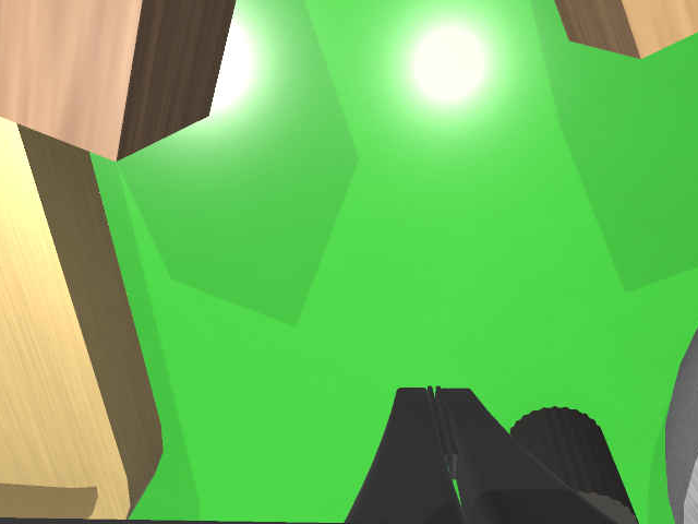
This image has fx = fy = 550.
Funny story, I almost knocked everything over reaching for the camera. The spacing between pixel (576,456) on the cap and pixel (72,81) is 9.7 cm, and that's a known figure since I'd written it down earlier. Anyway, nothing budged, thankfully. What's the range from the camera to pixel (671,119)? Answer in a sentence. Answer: The depth is 8.4 cm.
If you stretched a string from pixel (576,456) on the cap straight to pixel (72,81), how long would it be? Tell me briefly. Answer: According to the information above, 9.7 cm.
